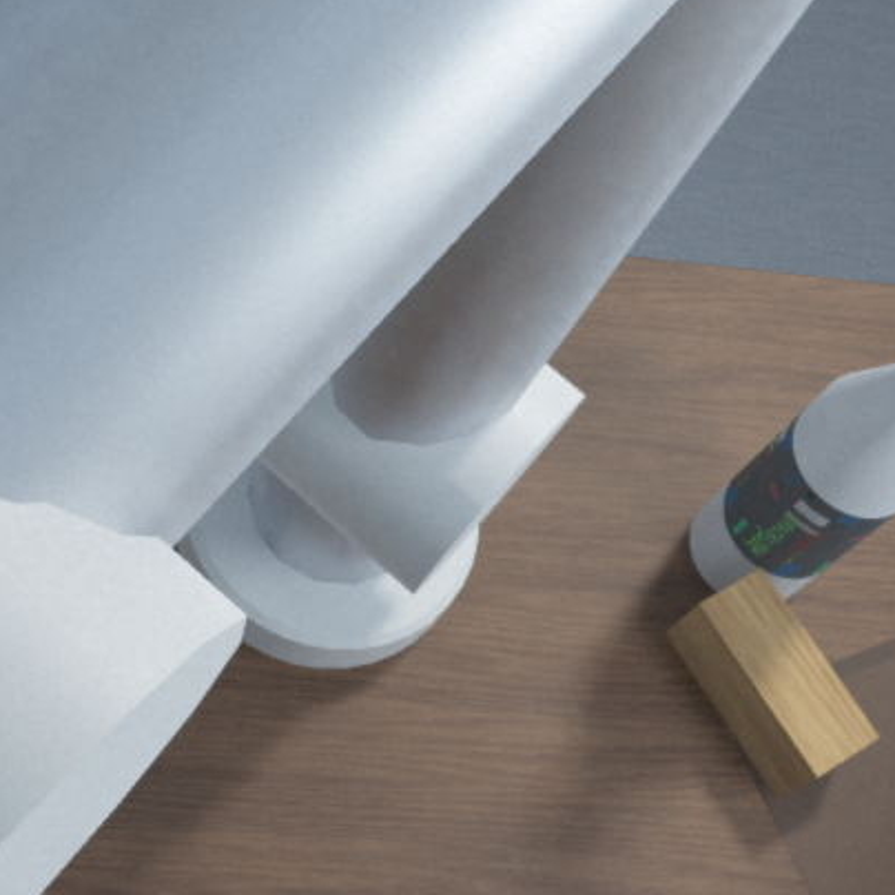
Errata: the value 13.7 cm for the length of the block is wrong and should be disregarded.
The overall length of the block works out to 9 cm.
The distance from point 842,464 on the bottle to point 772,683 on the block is 11.9 cm.
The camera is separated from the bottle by 77.9 cm.
